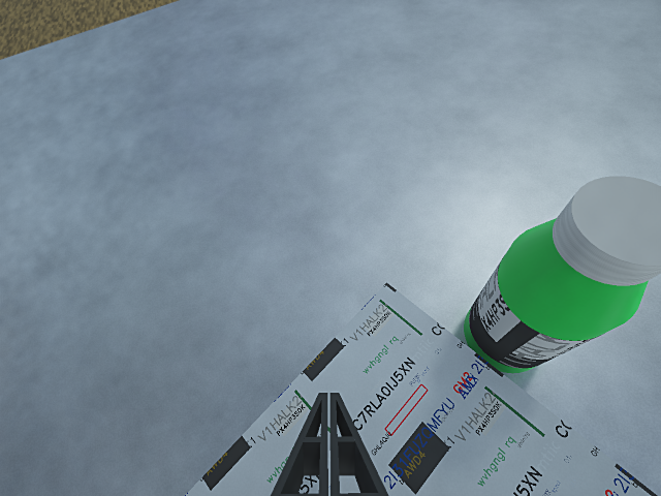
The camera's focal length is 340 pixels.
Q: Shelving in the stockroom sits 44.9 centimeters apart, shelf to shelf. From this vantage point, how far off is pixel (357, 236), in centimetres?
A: 24.1 centimeters
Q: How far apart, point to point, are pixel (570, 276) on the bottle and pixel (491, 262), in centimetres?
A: 11.5 centimeters
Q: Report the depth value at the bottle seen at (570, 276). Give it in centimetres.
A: 10.5 centimeters
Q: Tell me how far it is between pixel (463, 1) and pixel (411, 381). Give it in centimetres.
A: 40.9 centimeters
